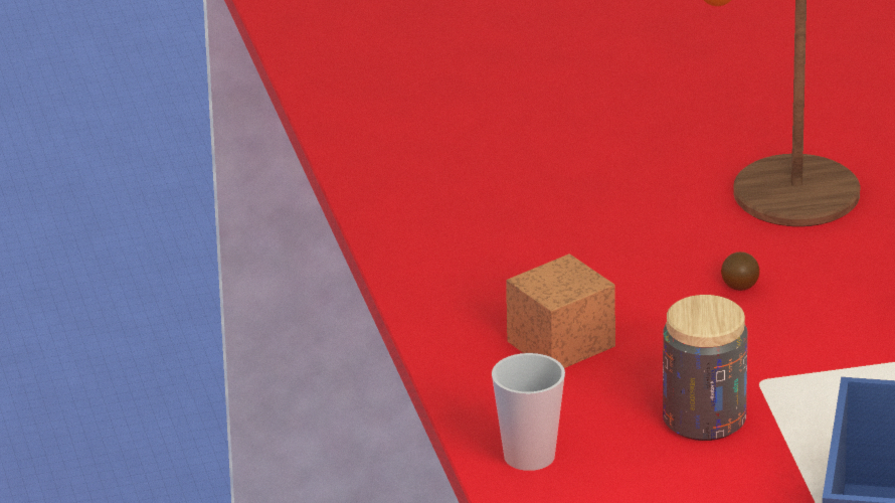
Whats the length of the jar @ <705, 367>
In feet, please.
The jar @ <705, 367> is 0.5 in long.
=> 0.5 in can't be right. It looks like about 0.5 feet.
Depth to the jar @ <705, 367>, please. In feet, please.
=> 13.2 feet
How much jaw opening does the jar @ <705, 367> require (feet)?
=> 0.3 feet
